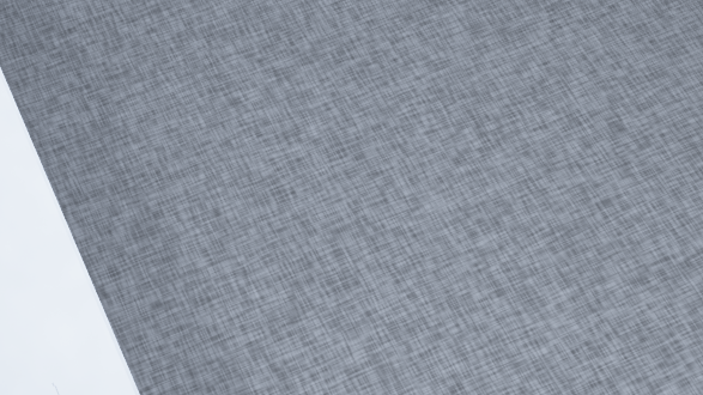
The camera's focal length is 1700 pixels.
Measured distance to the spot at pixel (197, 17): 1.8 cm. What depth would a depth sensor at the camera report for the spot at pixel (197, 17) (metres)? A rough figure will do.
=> That 1.8 cm doesn't fit this picture. I'd estimate 1.8 metres.
